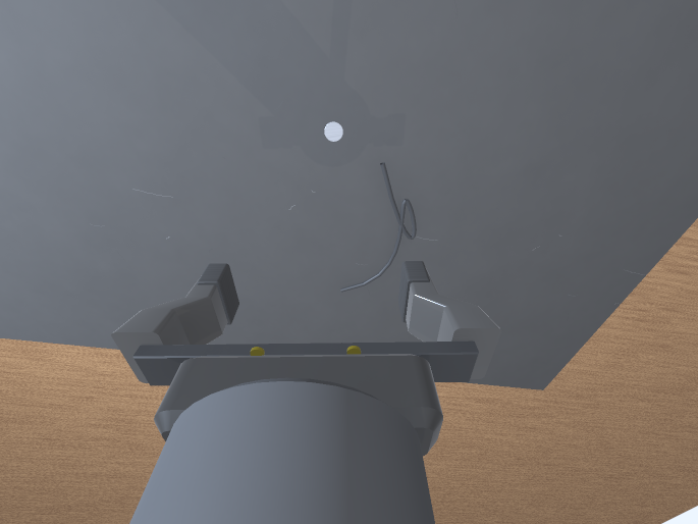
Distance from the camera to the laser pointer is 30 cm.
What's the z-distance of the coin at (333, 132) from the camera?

Roughly 36.6 cm.

